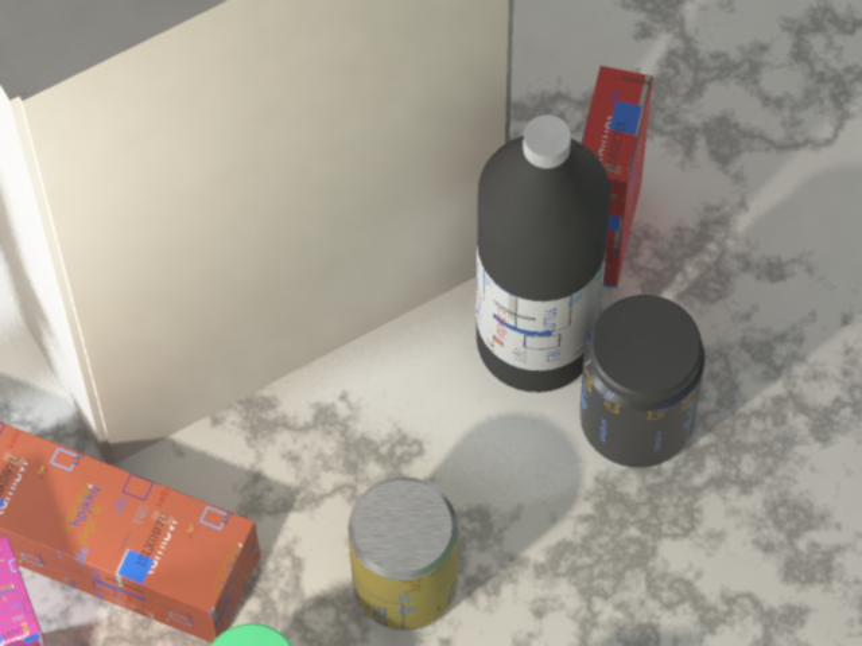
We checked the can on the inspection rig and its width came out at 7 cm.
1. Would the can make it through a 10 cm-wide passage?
yes
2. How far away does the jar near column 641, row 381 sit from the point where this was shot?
The range from the camera to the jar near column 641, row 381 is 215 cm.
